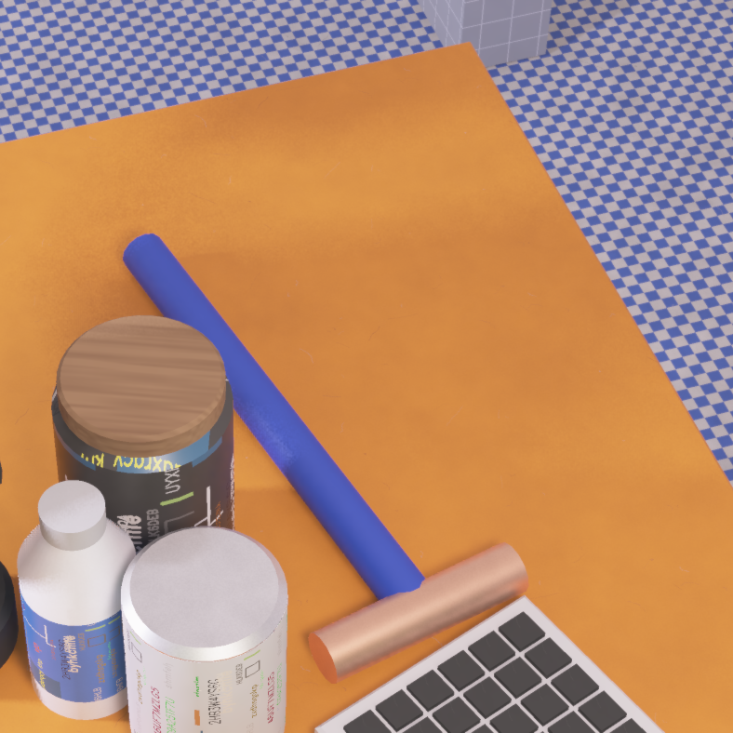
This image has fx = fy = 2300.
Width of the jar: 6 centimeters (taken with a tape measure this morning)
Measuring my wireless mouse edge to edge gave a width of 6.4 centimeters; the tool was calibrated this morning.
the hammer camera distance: 84 centimeters
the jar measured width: 6 centimeters
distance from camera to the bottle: 75 centimeters
